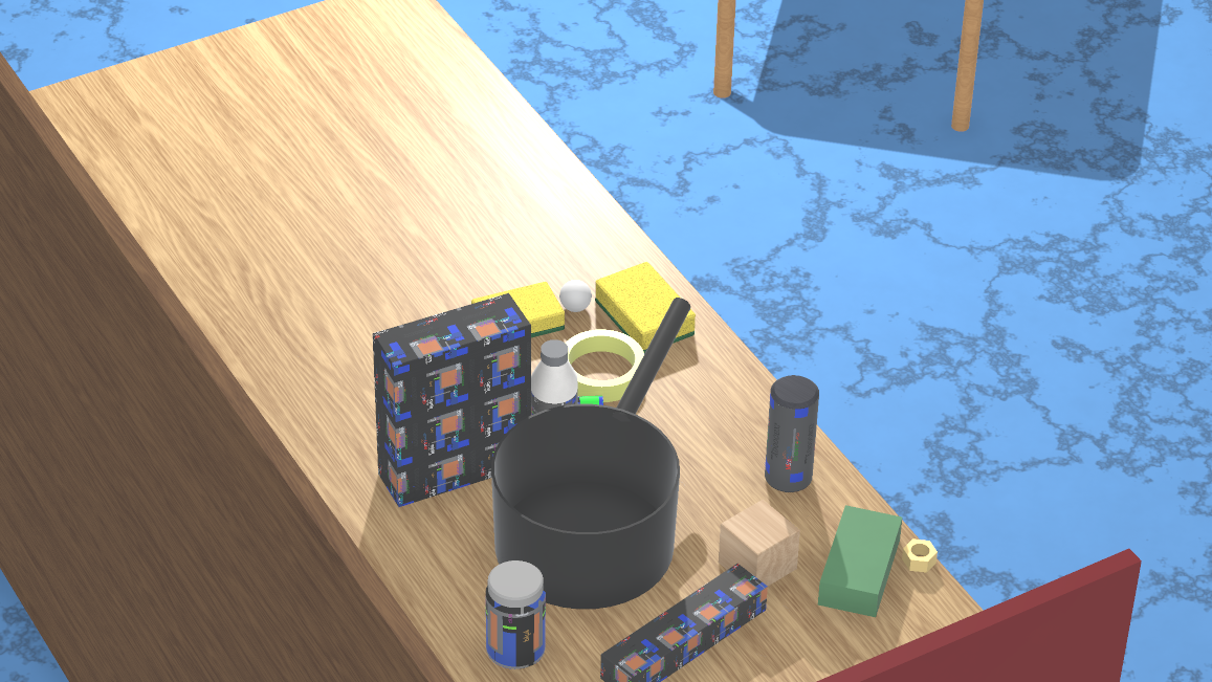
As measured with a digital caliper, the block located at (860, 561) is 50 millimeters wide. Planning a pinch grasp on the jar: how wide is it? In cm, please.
Approx. 5 cm
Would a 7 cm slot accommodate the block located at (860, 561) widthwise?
Yes
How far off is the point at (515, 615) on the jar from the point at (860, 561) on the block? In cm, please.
Approx. 30 cm
